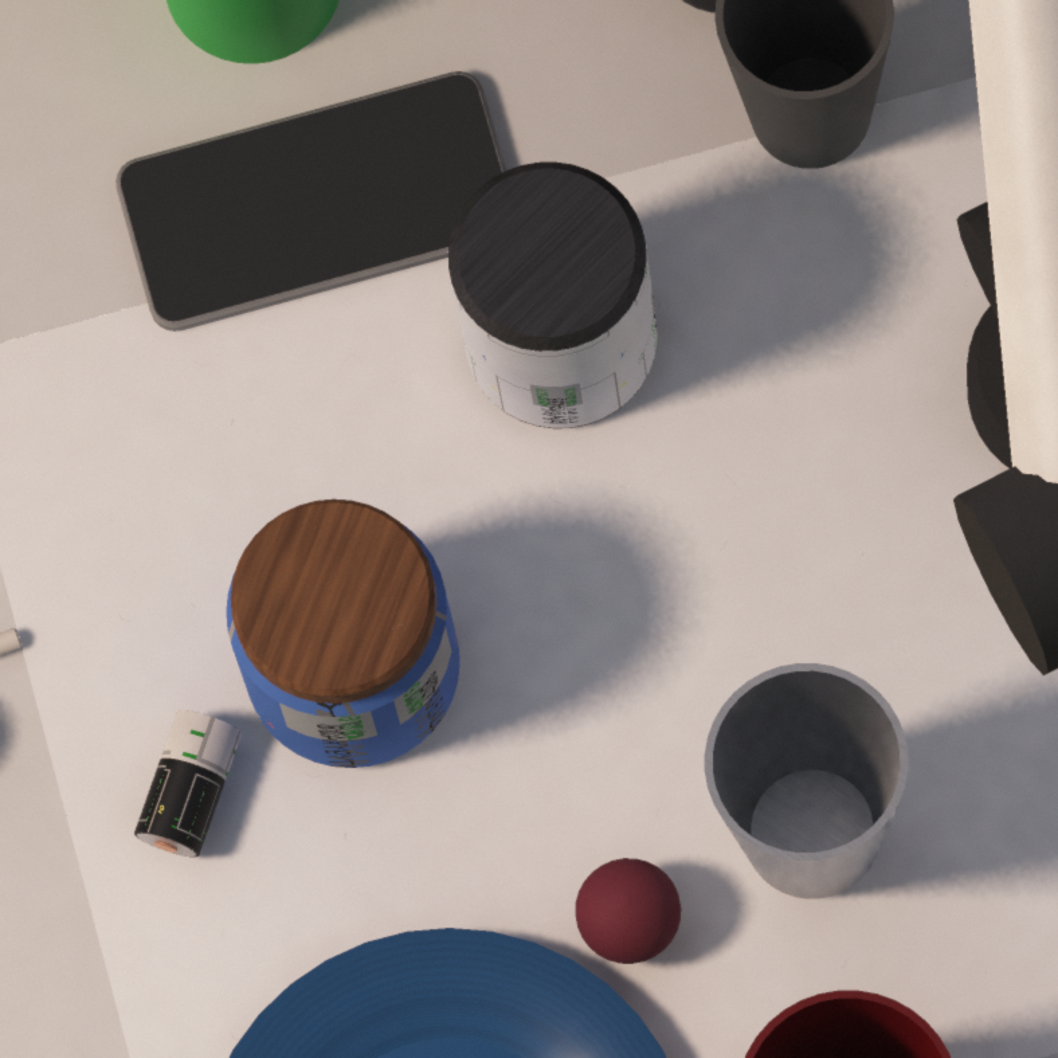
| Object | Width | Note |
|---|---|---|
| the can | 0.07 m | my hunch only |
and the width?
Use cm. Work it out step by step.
Distance from the camera ~ 299.8 cm
Edges: (458, 314), (648, 276)
Size in pixels = sqrt((648 - 458)**2 + (314 - 276)**2) = 194 px
Focal length ~ 8060 px
Real size = distance from the camera * size in pixels / focal length = 299.8 * 194 / 8060 = 7.2 cm
